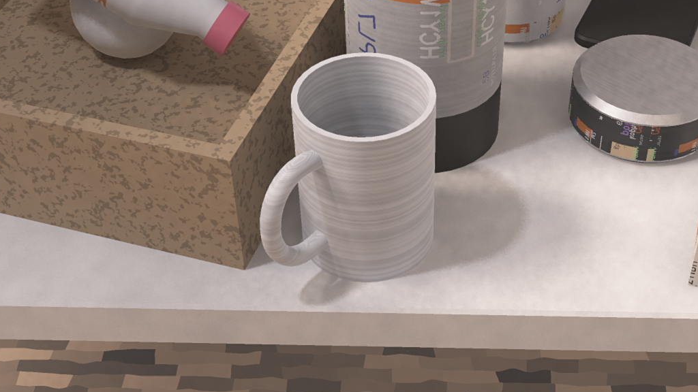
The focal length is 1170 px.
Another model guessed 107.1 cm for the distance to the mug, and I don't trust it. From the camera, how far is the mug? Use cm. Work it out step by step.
Actual size ~ 11.5 cm
Endpoints: (345, 279), (351, 53)
Size in the image = sqrt((351 - 345)**2 + (279 - 53)**2) = 226 px
Distance = focal length * actual size / size in the image = 1170 * 11.5 / 226 = 59.5 cm
